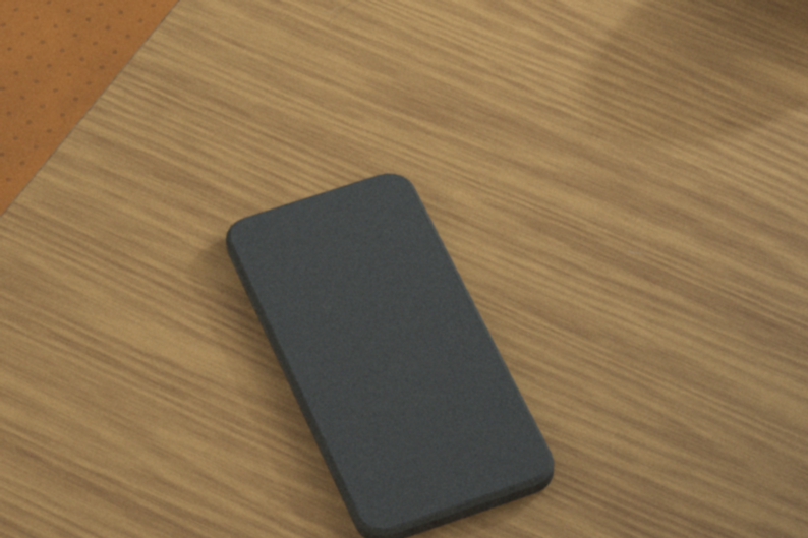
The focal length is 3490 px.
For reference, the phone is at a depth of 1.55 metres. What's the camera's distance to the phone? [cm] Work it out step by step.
Depth = 155.0 cm (your figure)
No estimate is needed, so the answer is 155.0 cm.
